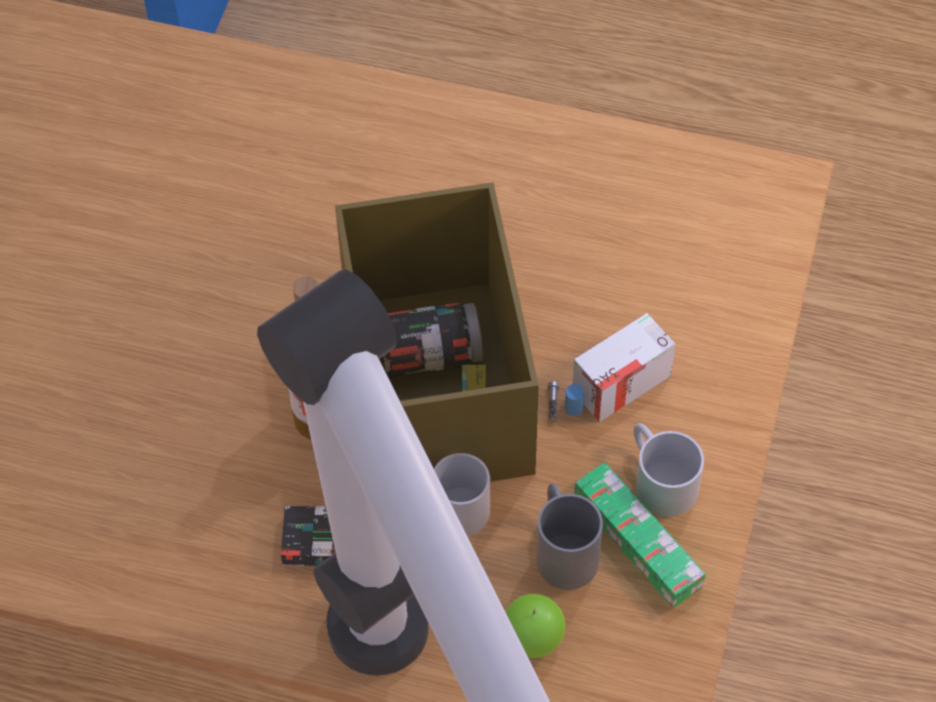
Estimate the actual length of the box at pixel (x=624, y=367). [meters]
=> 0.13 m.
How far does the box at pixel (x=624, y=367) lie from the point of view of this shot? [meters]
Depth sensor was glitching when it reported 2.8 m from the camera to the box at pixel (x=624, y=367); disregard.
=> 2.74 m.
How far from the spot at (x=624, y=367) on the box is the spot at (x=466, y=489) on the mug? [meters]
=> 0.25 m.
